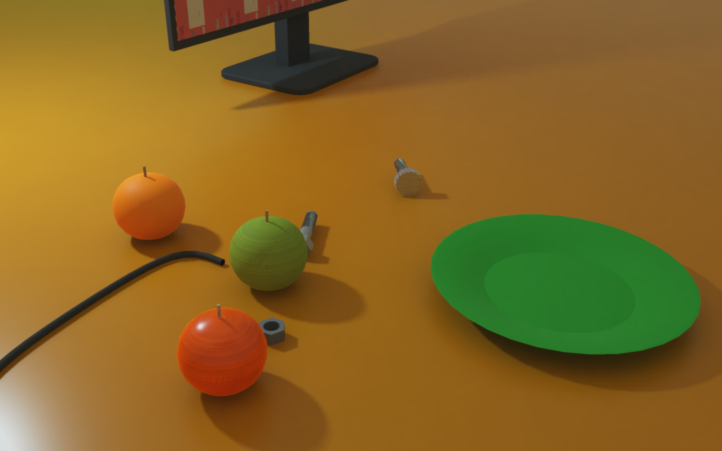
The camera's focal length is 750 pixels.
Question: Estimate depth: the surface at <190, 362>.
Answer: 48.2 centimeters

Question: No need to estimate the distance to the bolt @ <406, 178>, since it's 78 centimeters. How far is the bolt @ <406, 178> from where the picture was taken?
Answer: 78 centimeters

